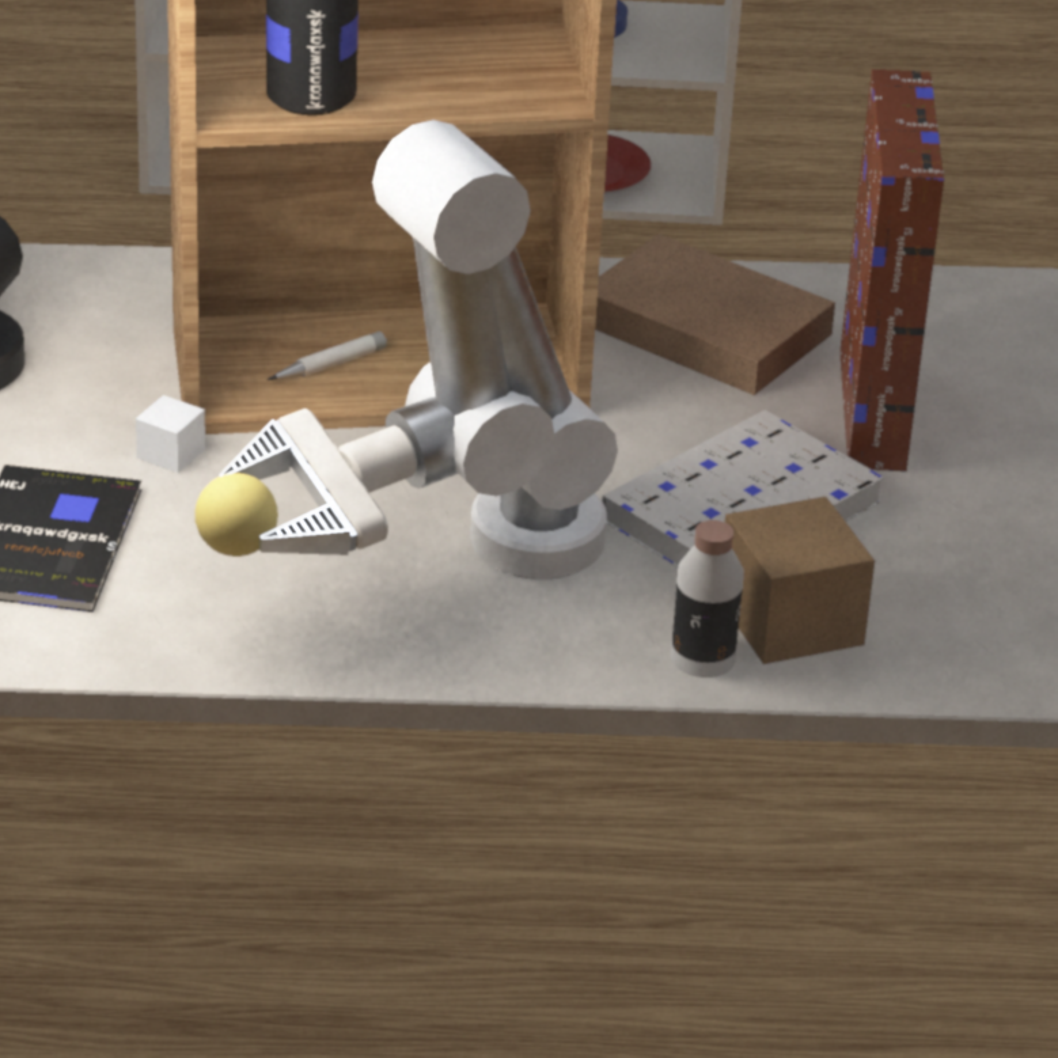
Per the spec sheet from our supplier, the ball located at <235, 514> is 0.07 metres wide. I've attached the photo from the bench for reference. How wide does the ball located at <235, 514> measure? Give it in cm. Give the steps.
True size = 7.0 cm (as stated)
There's nothing to calculate: the width is 7.0 cm.
